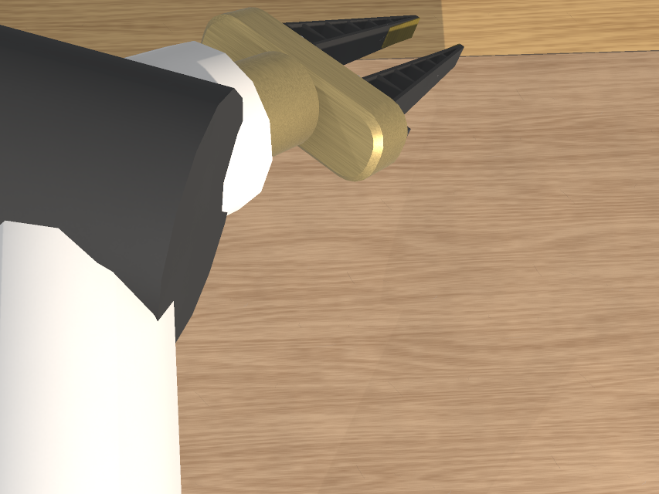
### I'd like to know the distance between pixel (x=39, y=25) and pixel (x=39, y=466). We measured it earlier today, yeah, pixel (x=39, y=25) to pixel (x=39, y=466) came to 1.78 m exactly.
1.78 m

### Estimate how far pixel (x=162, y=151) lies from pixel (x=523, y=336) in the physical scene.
0.582 m

